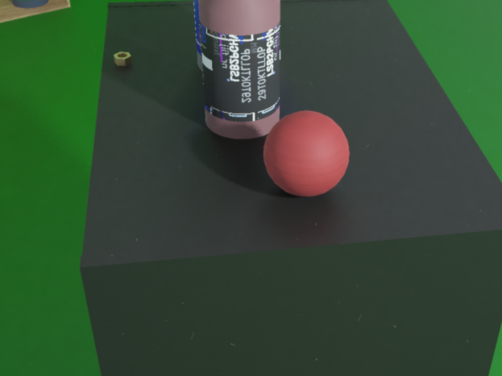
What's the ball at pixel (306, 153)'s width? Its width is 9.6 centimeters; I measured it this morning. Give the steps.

Real span = 9.6 cm, as given
Answer: 9.6 cm
